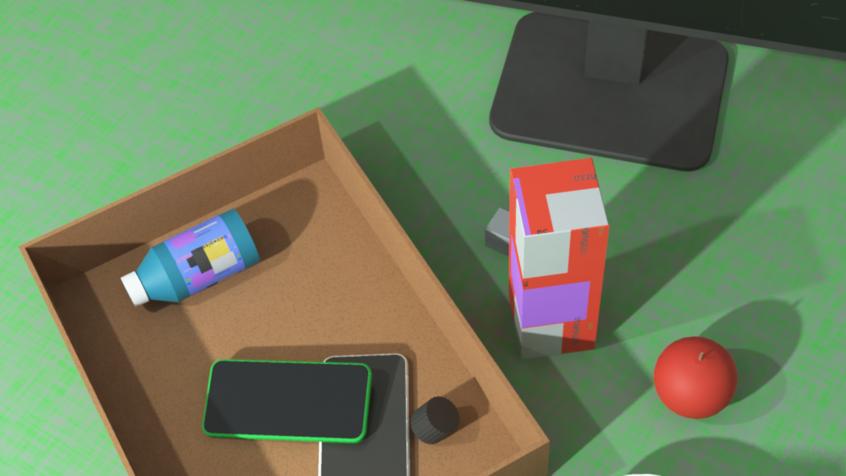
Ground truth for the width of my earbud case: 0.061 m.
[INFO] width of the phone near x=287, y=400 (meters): 0.069
